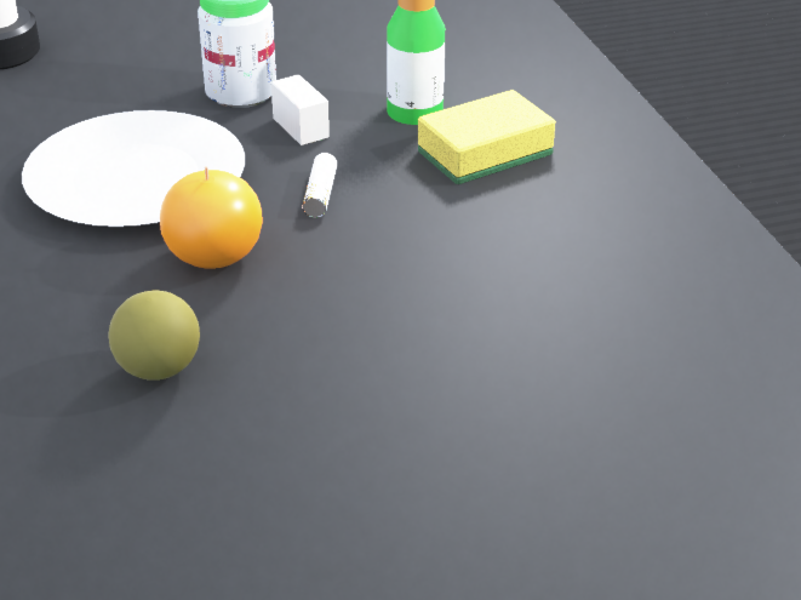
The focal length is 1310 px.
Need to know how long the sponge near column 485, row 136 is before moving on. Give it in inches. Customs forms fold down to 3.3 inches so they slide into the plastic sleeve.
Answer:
4.2 inches
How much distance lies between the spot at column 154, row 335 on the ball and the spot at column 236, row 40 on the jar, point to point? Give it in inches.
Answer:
14.2 inches
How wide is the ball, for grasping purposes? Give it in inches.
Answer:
2.2 inches
